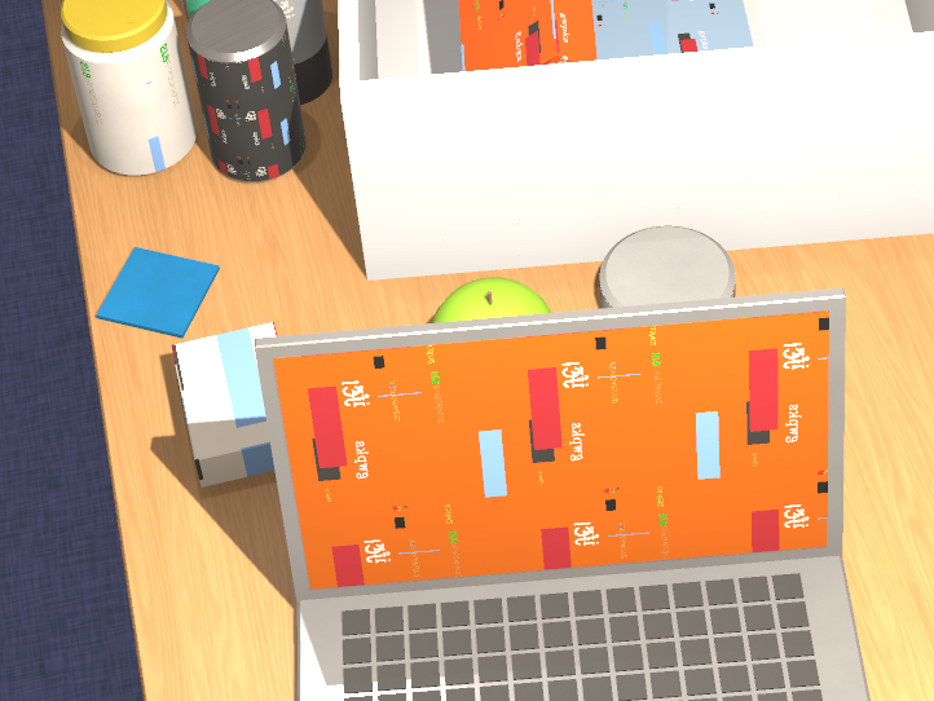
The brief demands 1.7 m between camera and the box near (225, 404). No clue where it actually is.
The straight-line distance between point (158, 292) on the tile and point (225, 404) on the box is 0.13 m.
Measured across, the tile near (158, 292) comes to 0.06 m.
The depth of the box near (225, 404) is 1.51 m.
